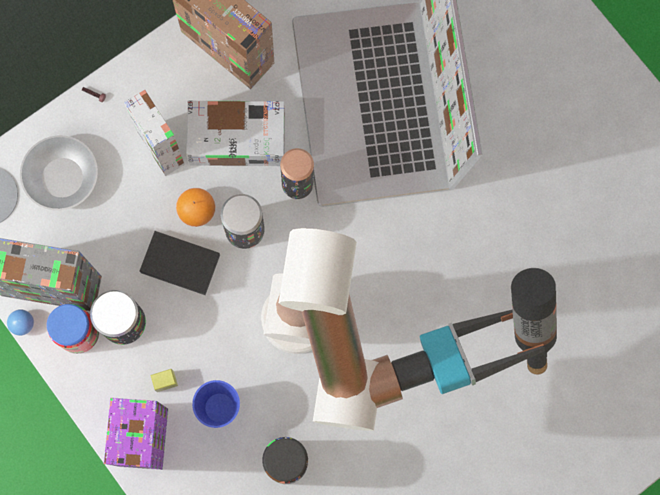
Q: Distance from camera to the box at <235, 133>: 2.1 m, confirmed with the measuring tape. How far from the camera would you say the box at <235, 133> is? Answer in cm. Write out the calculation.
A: Distance ~ 210.0 cm, as given
There's nothing to calculate: the depth is 210.0 cm.
